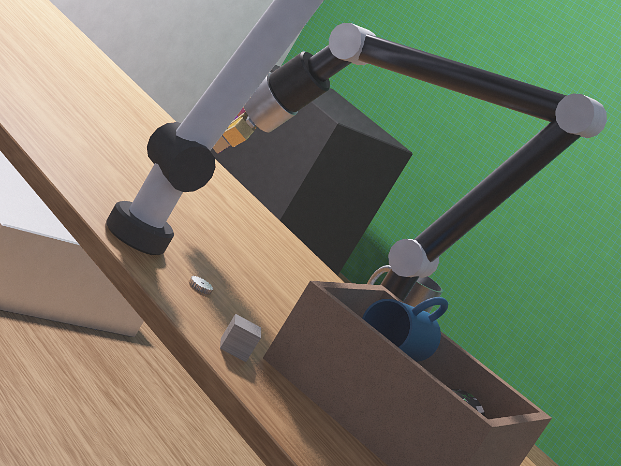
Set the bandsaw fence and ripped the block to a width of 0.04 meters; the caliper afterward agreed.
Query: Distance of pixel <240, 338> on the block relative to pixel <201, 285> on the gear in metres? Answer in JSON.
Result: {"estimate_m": 0.17}
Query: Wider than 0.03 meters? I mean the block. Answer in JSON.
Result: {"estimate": true}
